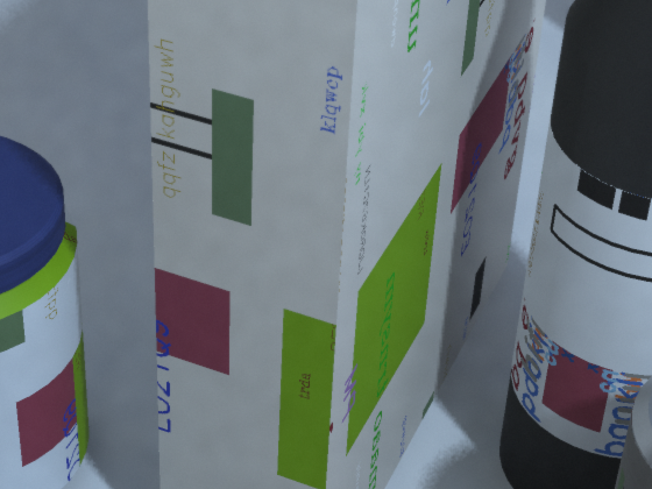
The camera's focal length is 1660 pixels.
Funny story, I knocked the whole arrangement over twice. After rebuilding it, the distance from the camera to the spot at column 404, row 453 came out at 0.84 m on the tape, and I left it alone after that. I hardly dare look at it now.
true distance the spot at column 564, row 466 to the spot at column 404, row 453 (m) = 0.091
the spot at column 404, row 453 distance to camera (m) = 0.84
